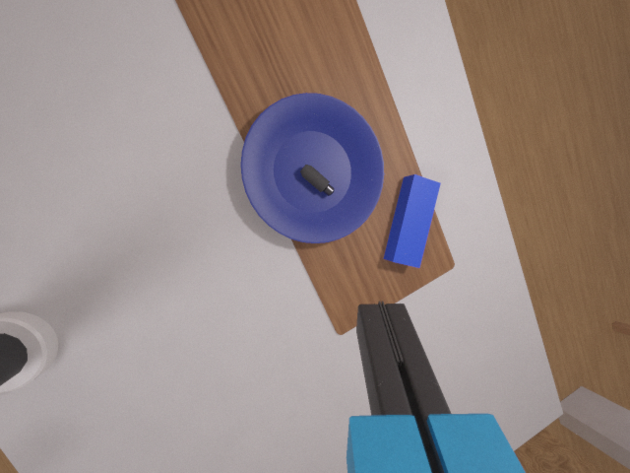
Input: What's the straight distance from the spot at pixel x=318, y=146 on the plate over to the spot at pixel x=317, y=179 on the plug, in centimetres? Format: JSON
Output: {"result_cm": 5.5}
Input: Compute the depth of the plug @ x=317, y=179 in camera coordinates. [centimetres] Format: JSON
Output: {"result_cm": 37.9}
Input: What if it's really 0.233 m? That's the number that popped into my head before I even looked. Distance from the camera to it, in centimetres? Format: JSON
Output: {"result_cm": 37.9}
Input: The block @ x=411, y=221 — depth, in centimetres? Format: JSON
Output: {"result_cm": 41.4}
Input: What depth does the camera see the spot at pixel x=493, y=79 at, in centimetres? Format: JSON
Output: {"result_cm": 122.1}
